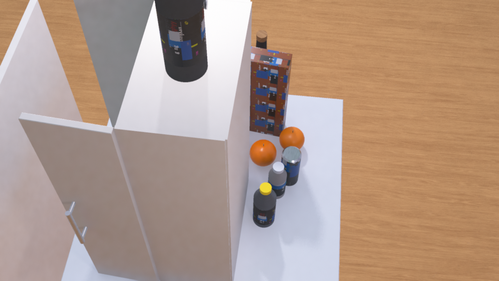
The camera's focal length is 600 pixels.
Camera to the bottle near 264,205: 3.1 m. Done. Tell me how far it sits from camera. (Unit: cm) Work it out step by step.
Depth ≈ 310.0 cm (from the question)
Answer: 310.0 cm
